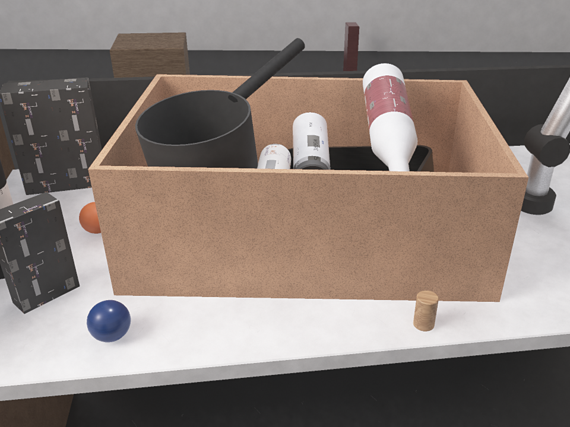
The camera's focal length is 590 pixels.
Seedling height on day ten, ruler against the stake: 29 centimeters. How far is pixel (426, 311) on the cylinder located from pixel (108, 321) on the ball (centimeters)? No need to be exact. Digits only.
44
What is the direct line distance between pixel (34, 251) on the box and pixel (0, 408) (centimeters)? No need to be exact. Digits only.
47
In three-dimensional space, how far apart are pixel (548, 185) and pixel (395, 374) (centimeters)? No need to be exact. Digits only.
79
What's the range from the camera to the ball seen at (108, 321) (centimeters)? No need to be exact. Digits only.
82
